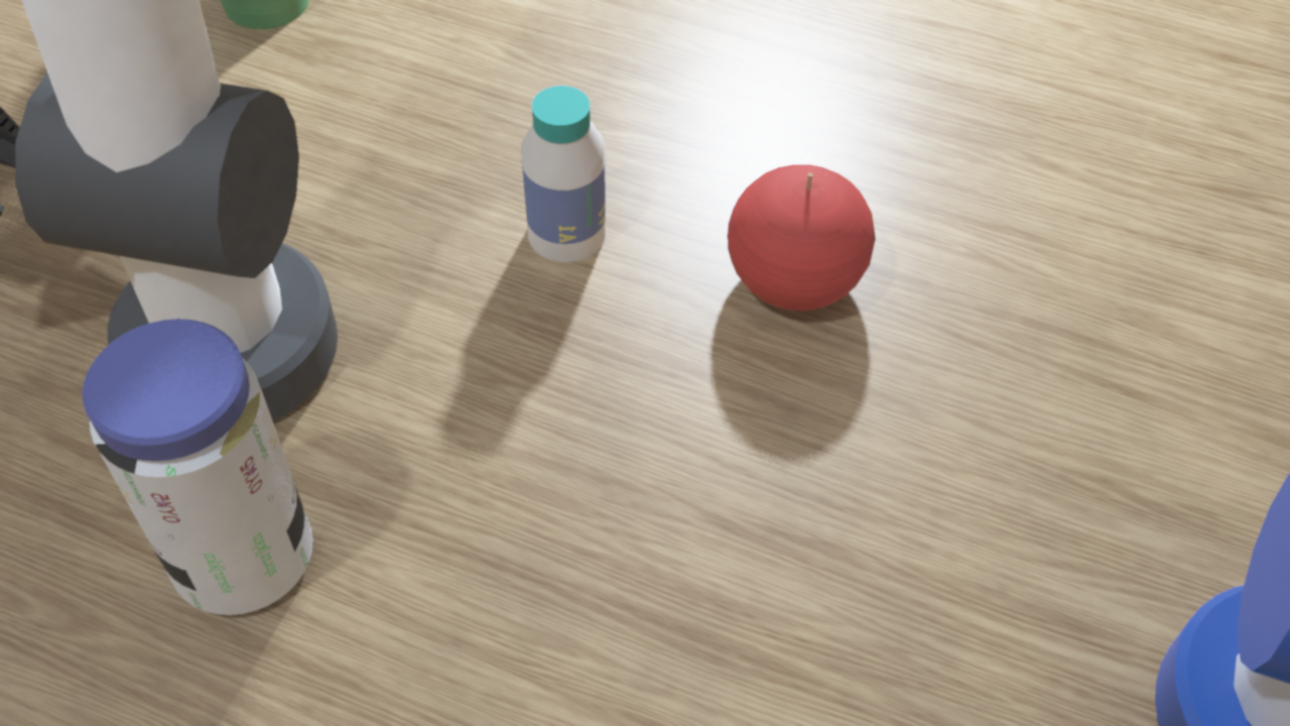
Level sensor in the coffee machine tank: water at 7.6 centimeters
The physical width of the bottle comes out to 4.3 centimeters.
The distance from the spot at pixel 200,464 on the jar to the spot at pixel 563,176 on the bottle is 25.9 centimeters.
